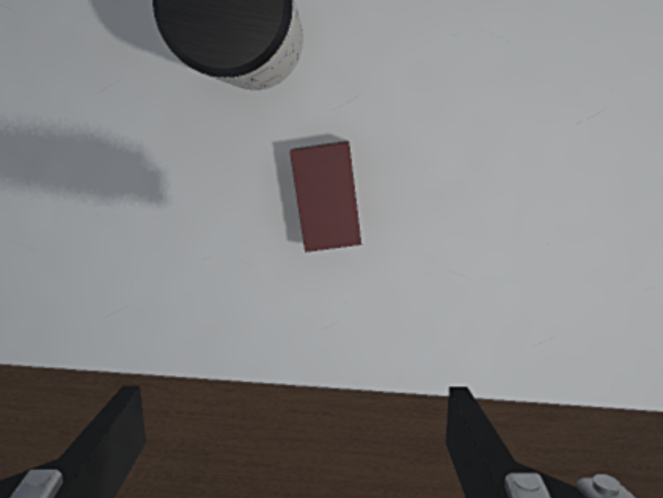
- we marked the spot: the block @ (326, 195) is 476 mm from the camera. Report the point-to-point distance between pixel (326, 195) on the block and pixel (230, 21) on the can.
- Approximately 186 mm
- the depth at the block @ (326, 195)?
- 476 mm
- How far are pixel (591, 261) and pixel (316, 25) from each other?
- Approximately 349 mm
